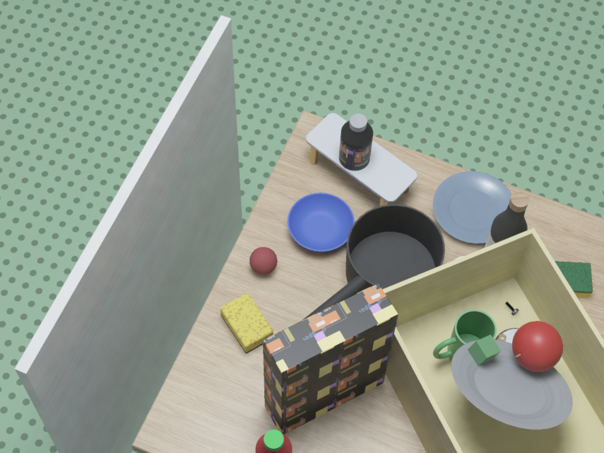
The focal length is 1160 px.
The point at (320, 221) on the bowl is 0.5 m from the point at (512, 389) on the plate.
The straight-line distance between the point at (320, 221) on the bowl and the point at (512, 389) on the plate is 0.5 m.
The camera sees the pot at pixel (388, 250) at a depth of 2.1 m.
